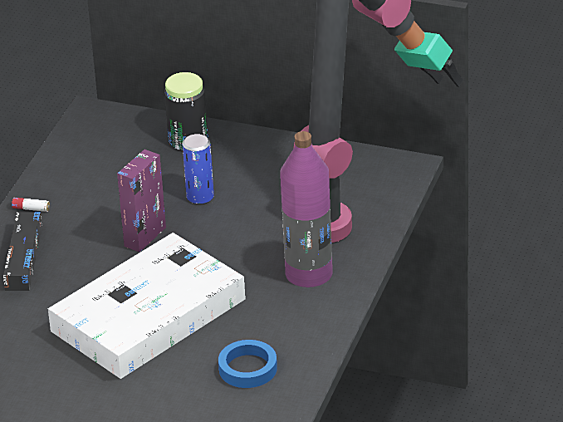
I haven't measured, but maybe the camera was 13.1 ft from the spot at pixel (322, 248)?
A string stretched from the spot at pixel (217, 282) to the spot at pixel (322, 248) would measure 0.7 ft.
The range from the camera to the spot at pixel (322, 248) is 16.1 ft.
